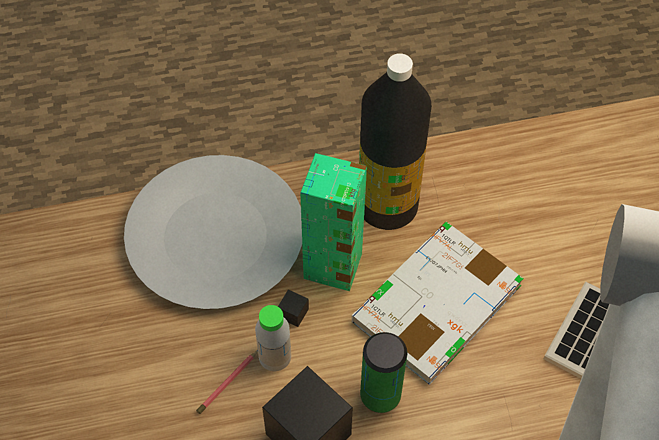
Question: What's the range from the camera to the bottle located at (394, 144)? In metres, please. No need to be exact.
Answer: Roughly 1.4 m.

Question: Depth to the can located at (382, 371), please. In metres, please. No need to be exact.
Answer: Maybe 1.3 m.

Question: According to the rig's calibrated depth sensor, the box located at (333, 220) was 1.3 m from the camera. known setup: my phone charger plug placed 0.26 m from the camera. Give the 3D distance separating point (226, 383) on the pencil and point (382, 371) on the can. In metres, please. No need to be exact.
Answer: I get 0.2 m.

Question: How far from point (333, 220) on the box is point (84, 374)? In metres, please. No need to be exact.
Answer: 0.4 m

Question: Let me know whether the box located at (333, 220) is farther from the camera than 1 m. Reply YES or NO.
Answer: YES.

